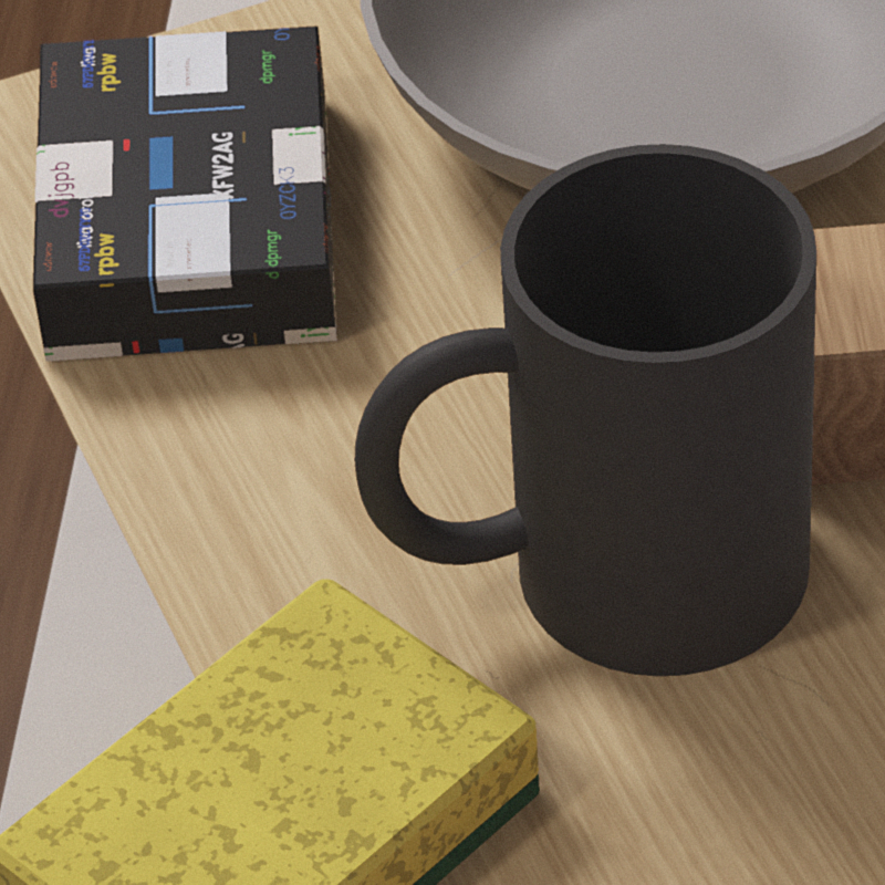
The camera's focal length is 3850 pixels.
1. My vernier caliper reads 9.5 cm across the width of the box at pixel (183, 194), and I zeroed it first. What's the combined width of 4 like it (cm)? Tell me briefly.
Going by the figure you gave, it's 38 centimeters.
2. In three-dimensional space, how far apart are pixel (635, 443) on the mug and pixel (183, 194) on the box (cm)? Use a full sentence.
Measured point to point, pixel (635, 443) on the mug and pixel (183, 194) on the box are 24 centimeters apart.
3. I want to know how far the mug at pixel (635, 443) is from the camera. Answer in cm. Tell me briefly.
The depth of the mug at pixel (635, 443) is 108.1 centimeters.
